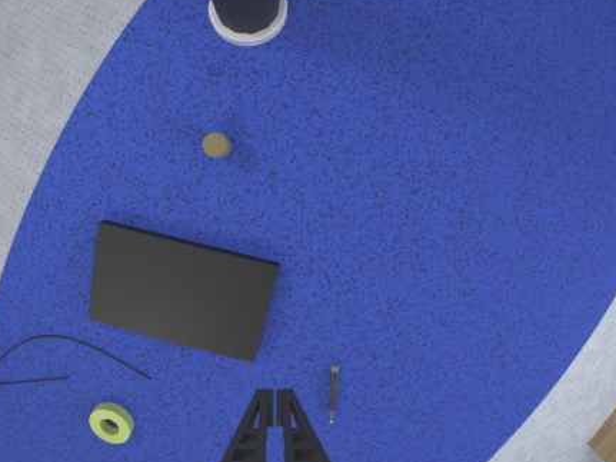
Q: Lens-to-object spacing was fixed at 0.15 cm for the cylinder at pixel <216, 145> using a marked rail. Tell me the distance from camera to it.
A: It looks closer to 39.2 cm, so I'd double-check that 0.15 cm.
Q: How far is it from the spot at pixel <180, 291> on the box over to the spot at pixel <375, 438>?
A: 36.5 cm
